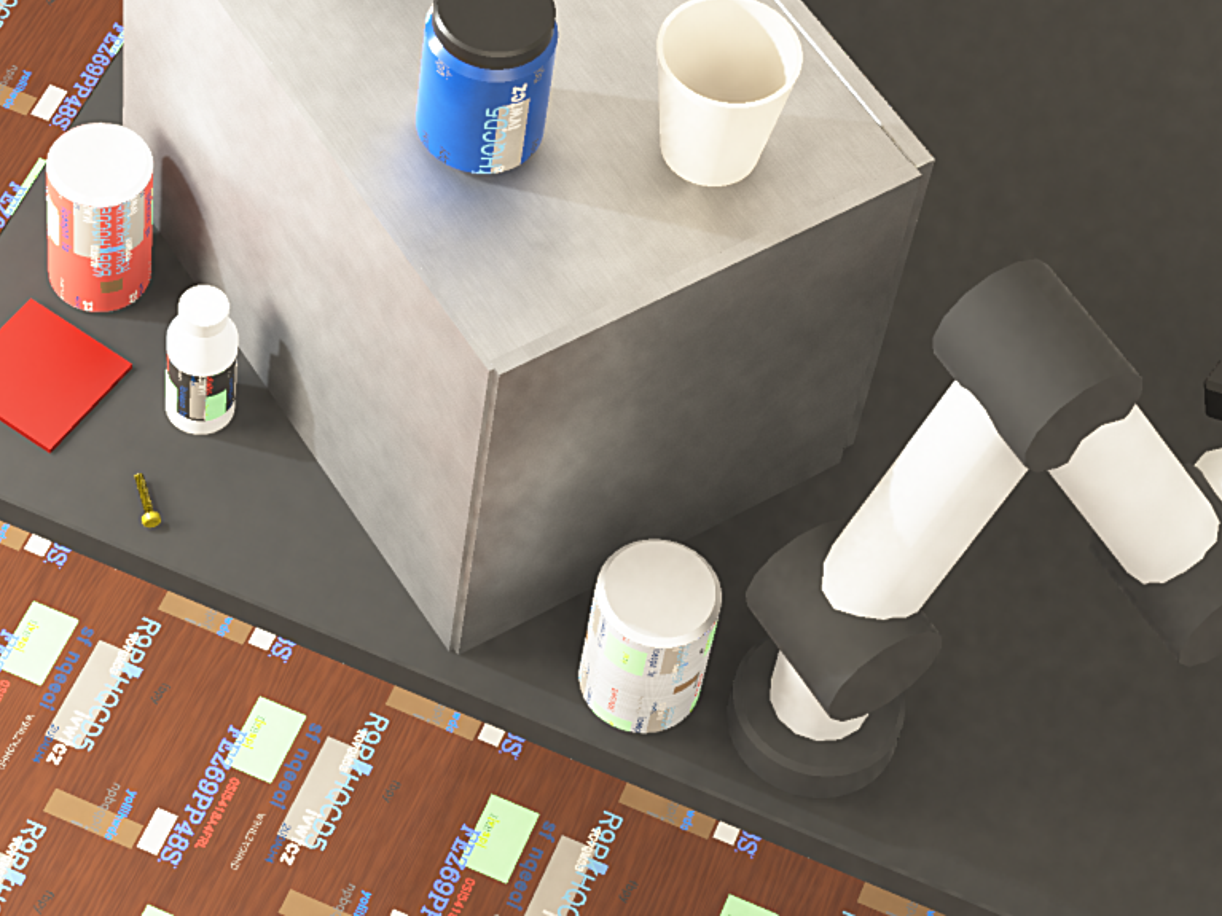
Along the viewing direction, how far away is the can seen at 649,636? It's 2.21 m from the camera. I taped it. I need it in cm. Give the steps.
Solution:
Distance from the camera ≈ 221.0 cm (as stated)
So the depth is 221.0 cm.
